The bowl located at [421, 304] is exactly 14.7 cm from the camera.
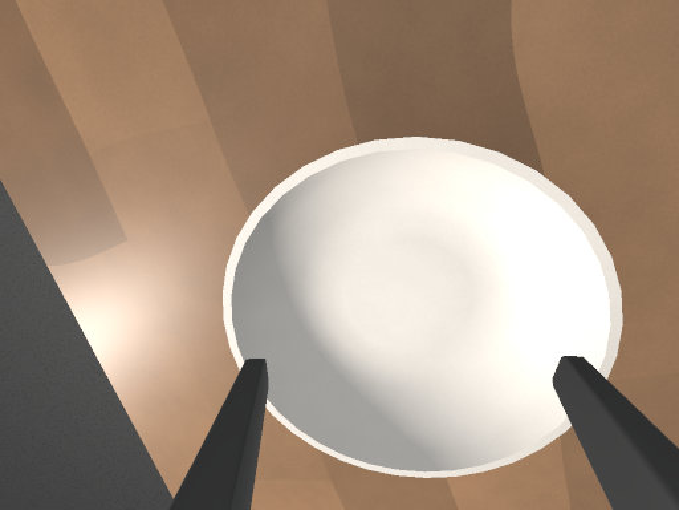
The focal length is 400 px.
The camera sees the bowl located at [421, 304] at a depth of 14.7 cm.
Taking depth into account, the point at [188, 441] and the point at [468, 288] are 16 cm apart.
